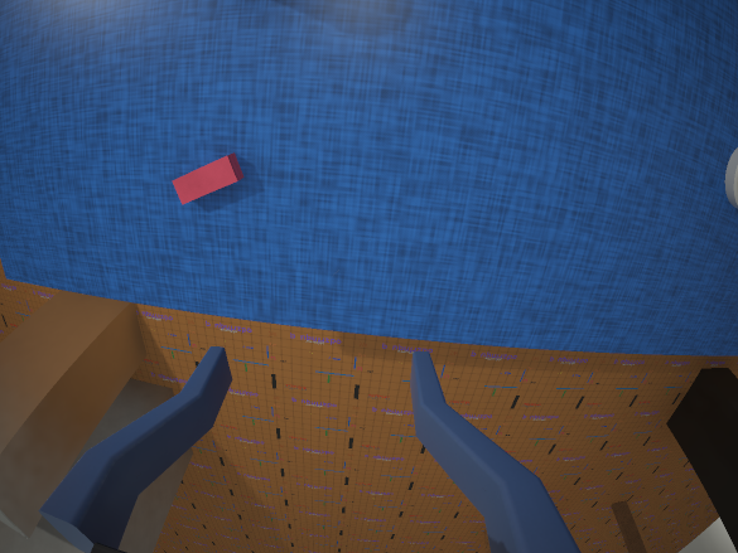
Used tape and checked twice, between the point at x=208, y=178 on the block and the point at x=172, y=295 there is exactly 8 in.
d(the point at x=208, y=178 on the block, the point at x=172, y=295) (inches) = 8
